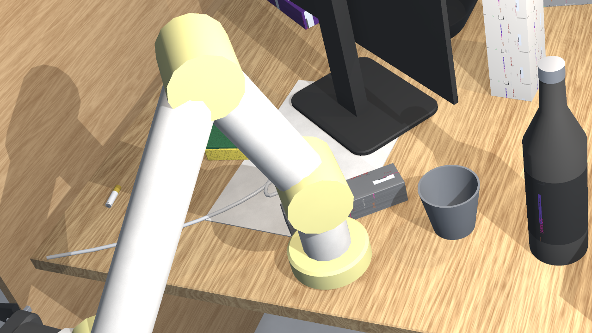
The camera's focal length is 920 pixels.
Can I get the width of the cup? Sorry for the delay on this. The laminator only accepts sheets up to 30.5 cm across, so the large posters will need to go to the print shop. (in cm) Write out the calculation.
Depth ≈ 125.9 cm
Endpoints: (420, 198), (477, 205)
Apparent span = sqrt((477 - 420)^2 + (205 - 198)^2) = 57 px
True span = depth * apparent span / focal length = 125.9 * 57 / 920 = 7.8 cm
